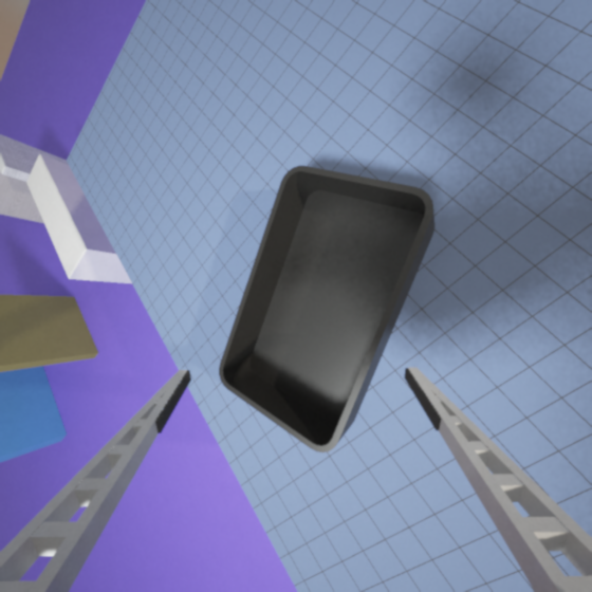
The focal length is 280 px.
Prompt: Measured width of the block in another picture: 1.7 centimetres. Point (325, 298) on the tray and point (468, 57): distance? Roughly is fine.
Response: Roughly 17 centimetres.

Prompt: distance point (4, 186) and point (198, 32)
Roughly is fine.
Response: Roughly 240 centimetres.

